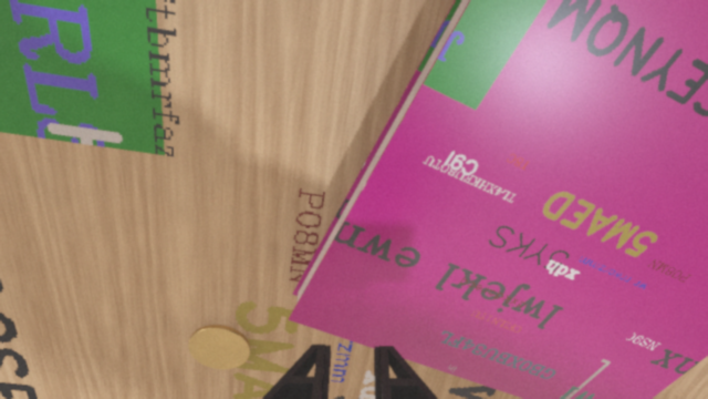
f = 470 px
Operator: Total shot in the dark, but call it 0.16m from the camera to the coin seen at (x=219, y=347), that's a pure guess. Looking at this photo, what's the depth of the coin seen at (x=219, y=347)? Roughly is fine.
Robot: around 0.18m
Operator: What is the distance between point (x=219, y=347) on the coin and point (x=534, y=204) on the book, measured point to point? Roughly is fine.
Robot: around 0.13m
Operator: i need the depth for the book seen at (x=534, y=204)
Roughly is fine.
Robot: around 0.13m
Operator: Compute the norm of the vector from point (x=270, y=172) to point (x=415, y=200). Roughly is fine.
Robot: around 0.05m
